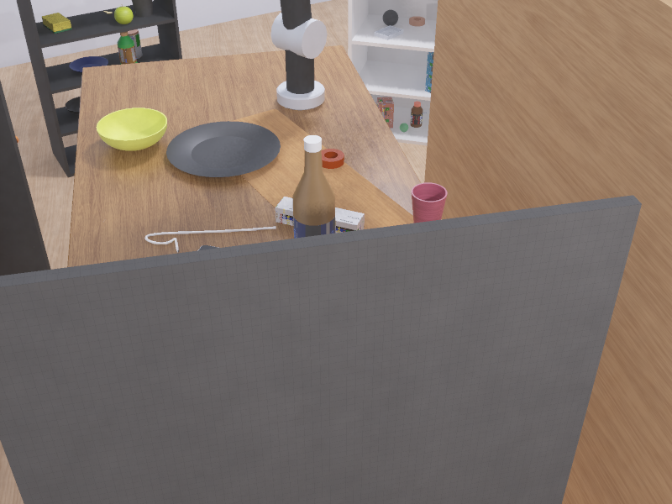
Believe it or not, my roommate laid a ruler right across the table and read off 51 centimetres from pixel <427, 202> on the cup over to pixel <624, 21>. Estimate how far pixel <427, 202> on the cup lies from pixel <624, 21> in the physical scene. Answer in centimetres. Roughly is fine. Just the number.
51
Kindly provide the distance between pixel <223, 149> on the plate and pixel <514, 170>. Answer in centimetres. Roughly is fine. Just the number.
77
